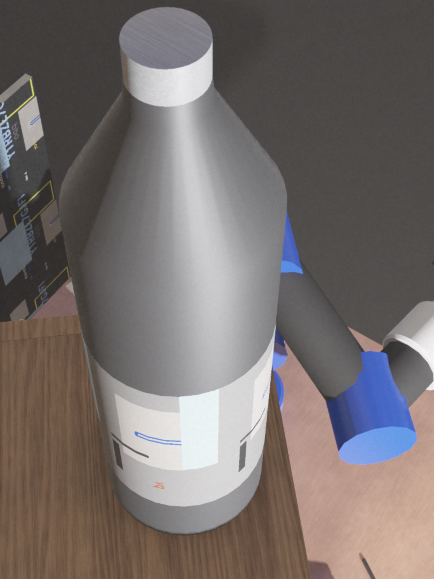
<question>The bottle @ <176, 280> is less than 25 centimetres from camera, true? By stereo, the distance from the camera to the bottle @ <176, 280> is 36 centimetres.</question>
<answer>No.</answer>
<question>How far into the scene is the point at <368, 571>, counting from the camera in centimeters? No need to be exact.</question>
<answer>117</answer>
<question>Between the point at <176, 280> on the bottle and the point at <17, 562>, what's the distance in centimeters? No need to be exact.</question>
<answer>26</answer>
